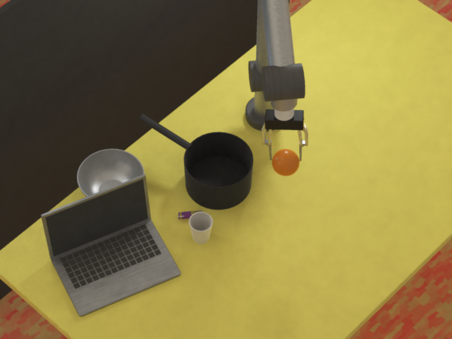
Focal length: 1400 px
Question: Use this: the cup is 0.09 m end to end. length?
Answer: 0.09 m end to end.

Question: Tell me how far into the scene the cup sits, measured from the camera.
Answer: Depth: 3.97 m.

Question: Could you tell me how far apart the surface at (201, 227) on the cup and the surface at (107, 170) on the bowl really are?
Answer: It comes to 0.34 m.

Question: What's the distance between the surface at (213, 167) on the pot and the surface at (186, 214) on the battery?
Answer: Straight line: 0.2 m.

